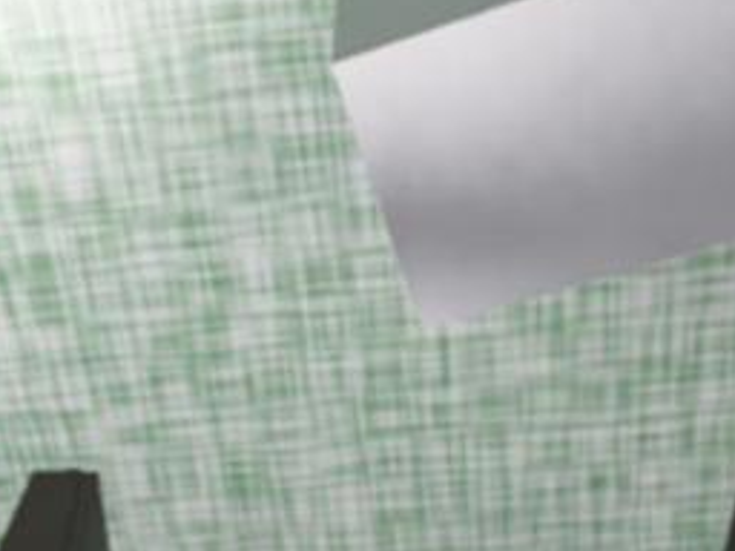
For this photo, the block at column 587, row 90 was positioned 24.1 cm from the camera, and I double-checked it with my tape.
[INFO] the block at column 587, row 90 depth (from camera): 24.1 cm
